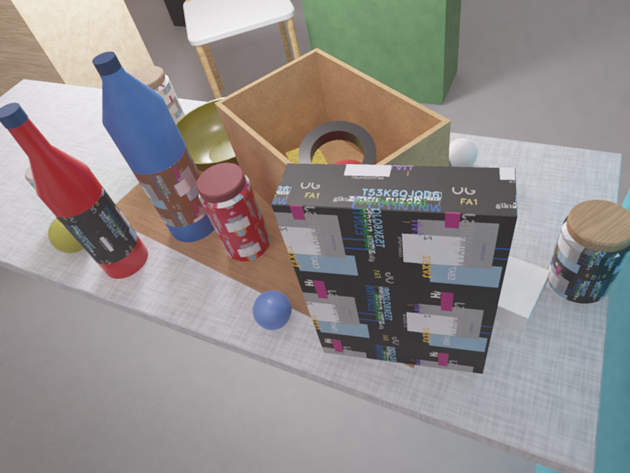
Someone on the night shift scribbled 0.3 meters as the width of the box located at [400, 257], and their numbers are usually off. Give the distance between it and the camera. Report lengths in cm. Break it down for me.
Physical span ≈ 19.7 cm
Endpoints: (293, 266), (505, 270)
Span in pixels = √((505 - 293)² + (270 - 266)²) = 212 px
Focal length ≈ 470 px
Depth = focal length × physical span / span in pixels = 470 × 19.7 / 212 = 43.7 cm
